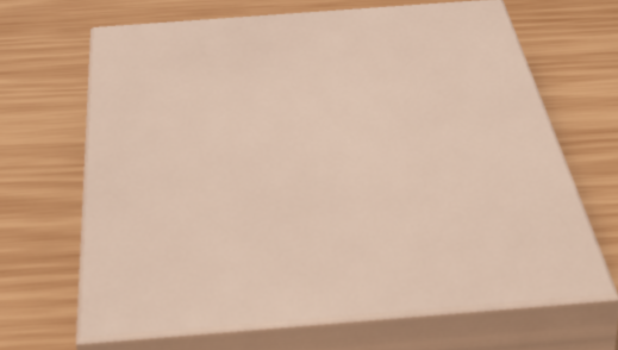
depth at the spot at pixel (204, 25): 359 mm.
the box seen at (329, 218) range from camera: 299 mm.
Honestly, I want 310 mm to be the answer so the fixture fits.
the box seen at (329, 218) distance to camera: 299 mm.
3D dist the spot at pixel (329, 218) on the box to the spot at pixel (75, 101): 100 mm.
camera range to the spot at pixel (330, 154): 316 mm.
